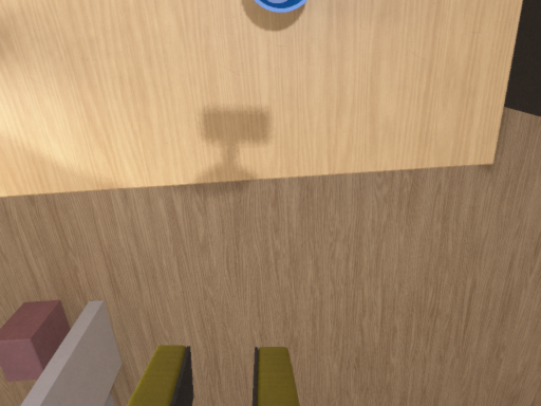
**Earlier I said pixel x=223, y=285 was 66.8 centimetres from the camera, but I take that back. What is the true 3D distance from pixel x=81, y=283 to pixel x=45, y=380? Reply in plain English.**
Measured in 3D, the distance from pixel x=81, y=283 to pixel x=45, y=380 is 41 centimetres.

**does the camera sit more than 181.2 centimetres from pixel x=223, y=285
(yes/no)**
no

